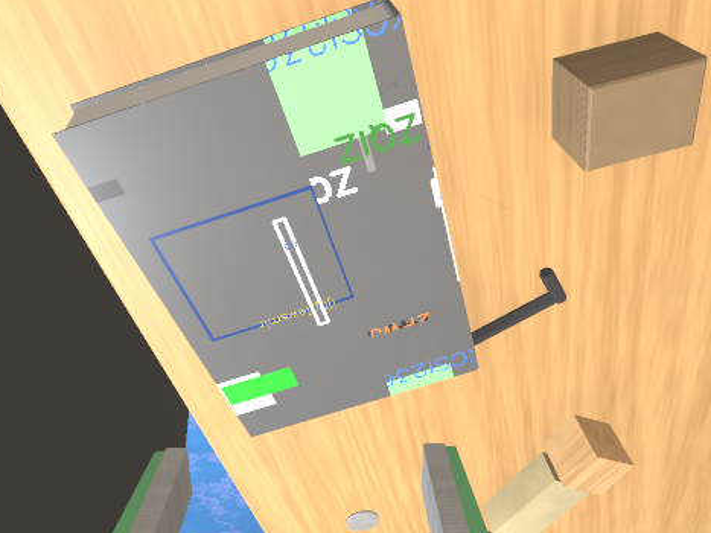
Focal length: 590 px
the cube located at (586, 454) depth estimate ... 36 centimeters
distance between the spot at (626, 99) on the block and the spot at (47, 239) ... 76 centimeters
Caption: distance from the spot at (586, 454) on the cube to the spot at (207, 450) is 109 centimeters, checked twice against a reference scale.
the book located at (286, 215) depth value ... 23 centimeters
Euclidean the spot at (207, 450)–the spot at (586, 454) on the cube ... 109 centimeters
